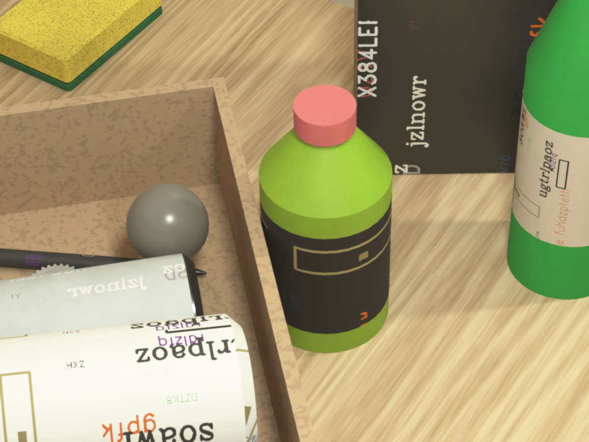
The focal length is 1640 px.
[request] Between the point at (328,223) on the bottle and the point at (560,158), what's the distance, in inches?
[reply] Around 4.8 inches.
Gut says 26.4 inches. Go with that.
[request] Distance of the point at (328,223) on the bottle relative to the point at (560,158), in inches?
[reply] Around 4.8 inches.
